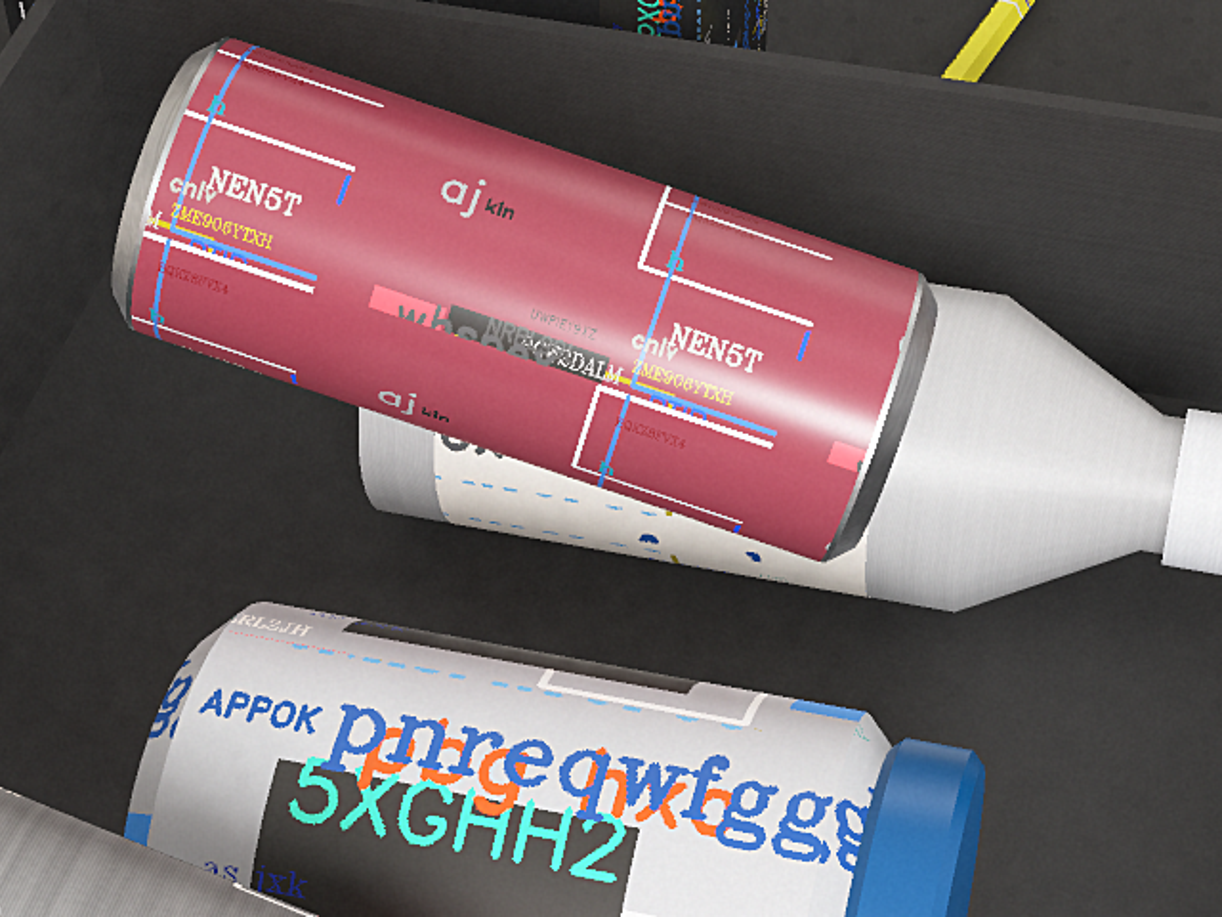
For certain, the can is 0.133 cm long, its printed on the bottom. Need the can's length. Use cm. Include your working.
0.133 cm can't be right, so I'll go by the picture.
Depth ≈ 48.0 cm
Endpoints: (136, 168), (904, 428)
Span in the image = √((904 − 136)² + (428 − 168)²) = 811 px
Focal length ≈ 2920 px
True span = depth × span in the image / focal length = 48.0 × 811 / 2920 = 13.3 cm
